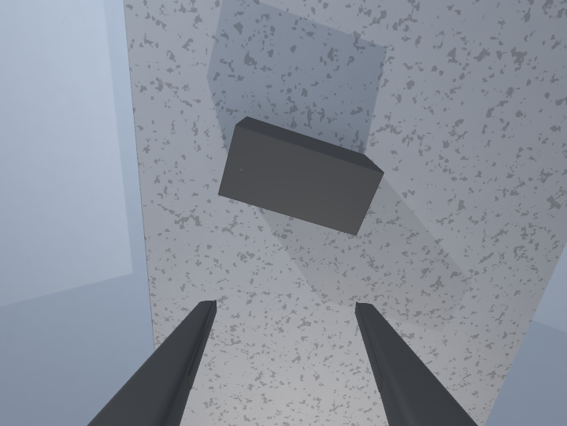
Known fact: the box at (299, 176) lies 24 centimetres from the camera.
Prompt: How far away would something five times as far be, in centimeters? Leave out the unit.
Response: 120

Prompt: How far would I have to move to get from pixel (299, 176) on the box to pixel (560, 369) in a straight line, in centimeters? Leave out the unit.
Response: 164.8

